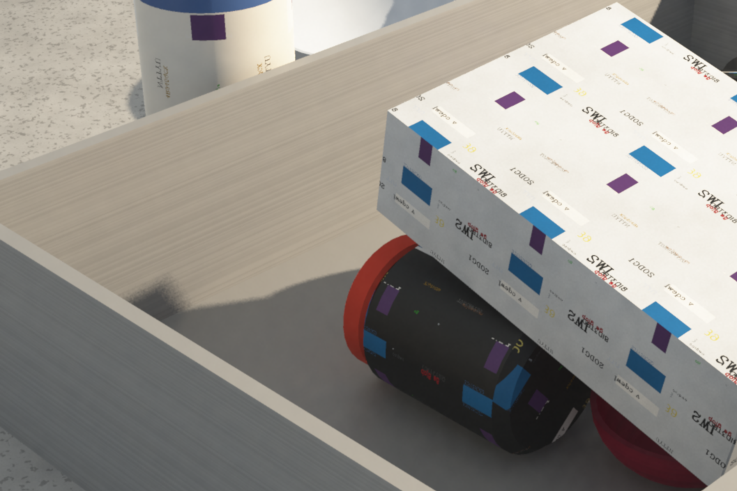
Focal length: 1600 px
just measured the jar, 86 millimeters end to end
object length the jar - 86 millimeters
